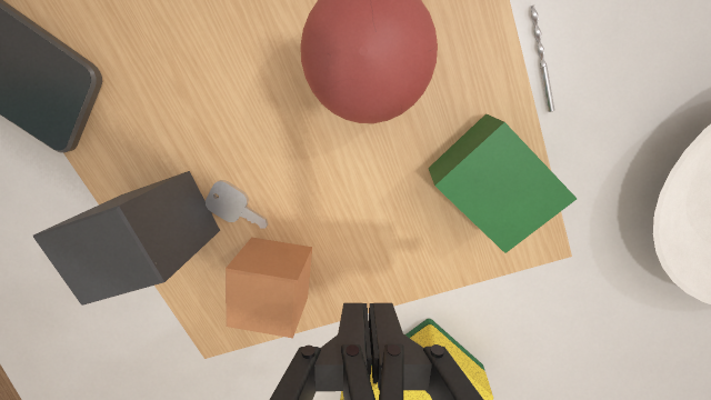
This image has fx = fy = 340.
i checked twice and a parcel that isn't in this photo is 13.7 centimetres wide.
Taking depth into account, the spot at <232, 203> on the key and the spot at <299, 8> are 13.2 centimetres apart.
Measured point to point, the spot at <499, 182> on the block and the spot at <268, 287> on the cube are 14.7 centimetres apart.
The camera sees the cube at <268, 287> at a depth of 21.1 centimetres.
